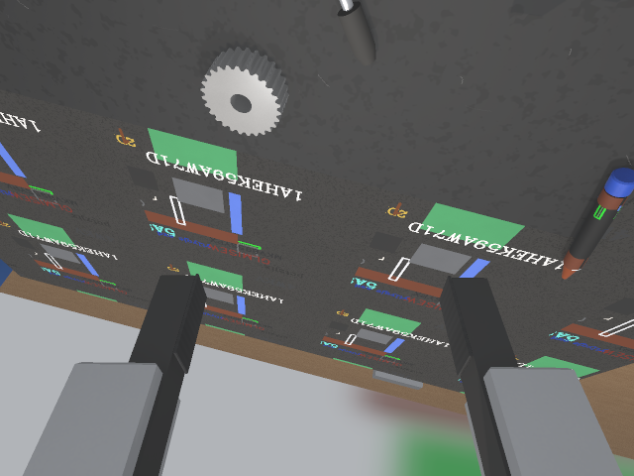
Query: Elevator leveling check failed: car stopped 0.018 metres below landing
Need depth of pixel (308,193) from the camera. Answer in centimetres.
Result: About 33.1 cm
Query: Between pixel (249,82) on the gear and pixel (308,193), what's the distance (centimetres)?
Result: About 12 cm
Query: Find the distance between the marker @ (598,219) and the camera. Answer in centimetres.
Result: About 26.5 cm
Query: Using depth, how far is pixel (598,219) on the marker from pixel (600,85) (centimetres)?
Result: About 9.9 cm
